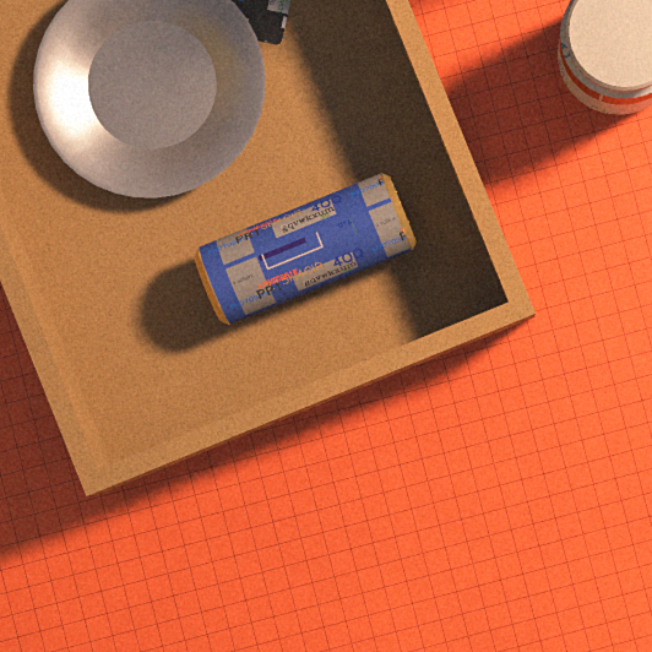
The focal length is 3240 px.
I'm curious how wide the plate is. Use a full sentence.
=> The width of the plate is 0.15 meters.
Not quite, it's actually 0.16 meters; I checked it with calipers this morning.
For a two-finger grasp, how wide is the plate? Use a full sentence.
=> For the plate, the width is 0.16 meters.
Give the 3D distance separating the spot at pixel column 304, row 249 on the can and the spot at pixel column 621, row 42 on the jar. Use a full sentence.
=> A straight line from the spot at pixel column 304, row 249 on the can to the spot at pixel column 621, row 42 on the jar would be 0.26 meters long.
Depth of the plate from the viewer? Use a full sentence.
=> The distance from the camera to the plate is 2.26 meters.
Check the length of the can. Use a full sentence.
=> The longest visible dimension of the can is 0.14 meters.
